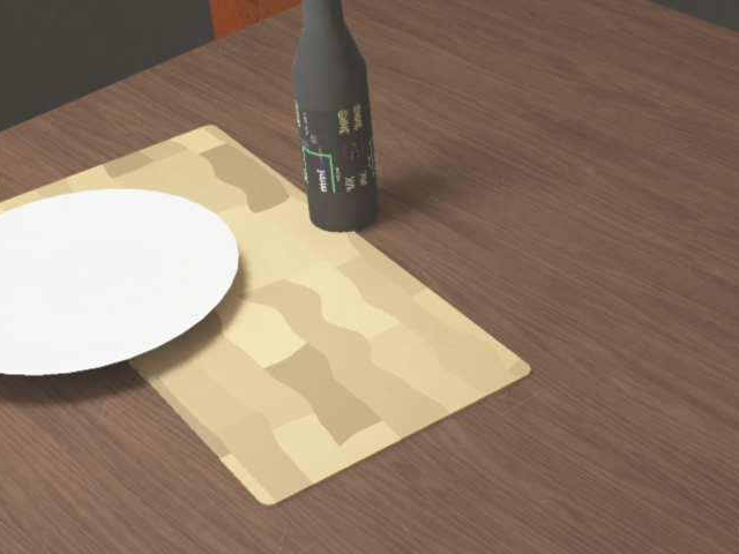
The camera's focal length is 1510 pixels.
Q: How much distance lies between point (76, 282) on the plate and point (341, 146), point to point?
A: Roughly 0.24 m
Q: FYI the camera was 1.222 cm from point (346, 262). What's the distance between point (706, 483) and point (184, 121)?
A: Roughly 0.674 m
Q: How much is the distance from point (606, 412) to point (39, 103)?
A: Roughly 2.519 m
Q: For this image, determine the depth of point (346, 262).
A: It looks closer to 1.222 m, so I'd double-check that 1.222 cm.
